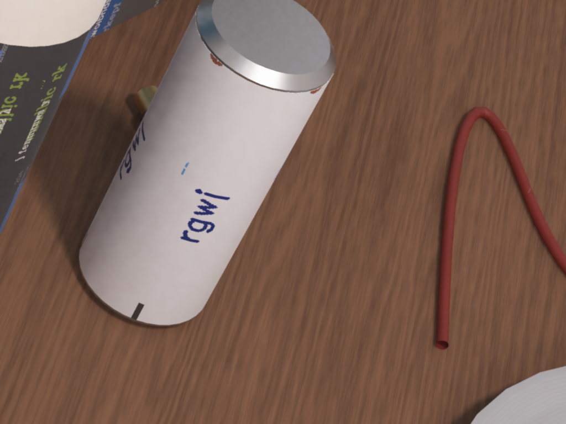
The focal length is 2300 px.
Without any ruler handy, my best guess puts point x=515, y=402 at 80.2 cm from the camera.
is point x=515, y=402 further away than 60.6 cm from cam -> yes
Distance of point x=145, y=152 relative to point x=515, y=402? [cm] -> 18.2
